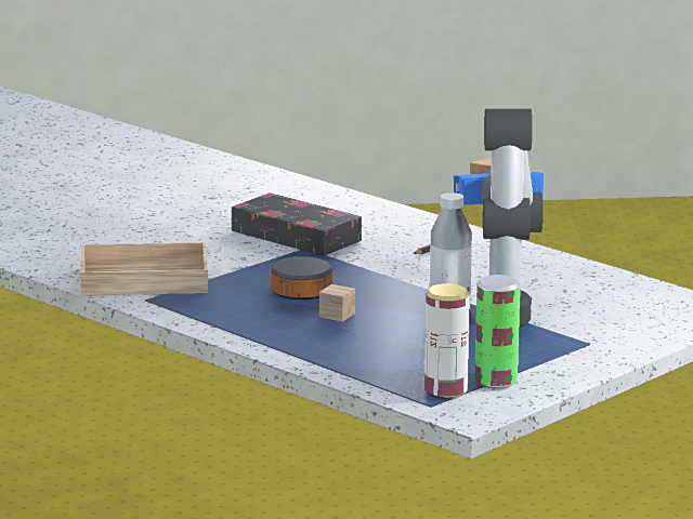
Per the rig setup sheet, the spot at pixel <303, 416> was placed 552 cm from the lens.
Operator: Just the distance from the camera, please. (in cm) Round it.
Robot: 552 cm.
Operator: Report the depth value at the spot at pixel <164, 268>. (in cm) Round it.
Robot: 383 cm.
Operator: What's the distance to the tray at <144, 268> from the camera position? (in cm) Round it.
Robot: 383 cm.
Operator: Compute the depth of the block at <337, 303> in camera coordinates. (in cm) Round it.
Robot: 364 cm.
